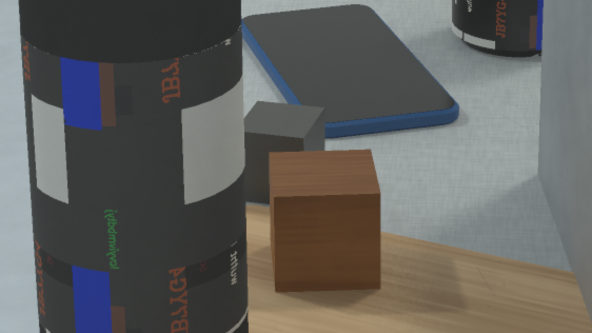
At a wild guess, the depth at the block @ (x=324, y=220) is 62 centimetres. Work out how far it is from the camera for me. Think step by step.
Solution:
Physical span: about 4.5 cm
Edges: (270, 222), (380, 219)
Apparent span = sqrt((380 - 270)^2 + (222 - 219)^2) = 110 px
Focal length: about 1950 px
Distance = focal length * physical span / apparent span = 1950 * 4.5 / 110 = 79.8 cm
